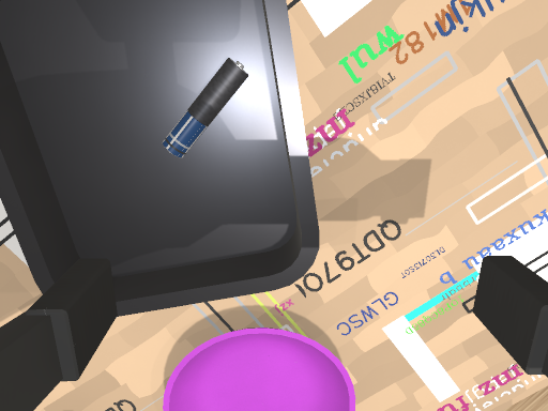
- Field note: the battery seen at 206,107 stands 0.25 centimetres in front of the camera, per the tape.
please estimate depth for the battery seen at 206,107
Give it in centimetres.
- 0.25 centimetres can't be right. It looks like about 15.5 centimetres.
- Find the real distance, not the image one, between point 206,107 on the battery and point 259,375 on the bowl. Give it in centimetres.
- 14 centimetres
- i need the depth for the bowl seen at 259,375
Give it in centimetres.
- 20.8 centimetres
